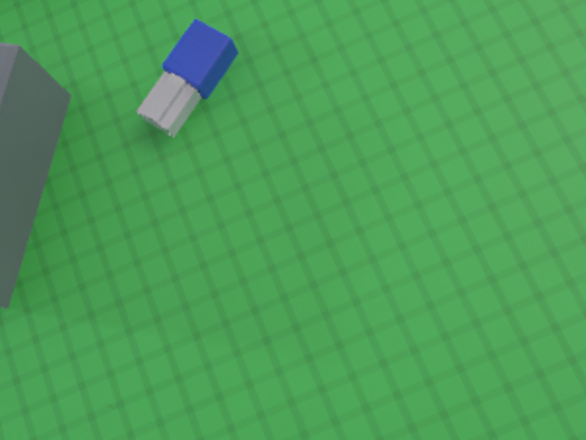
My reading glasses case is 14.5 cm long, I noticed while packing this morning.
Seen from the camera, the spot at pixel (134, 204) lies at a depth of 25 cm.
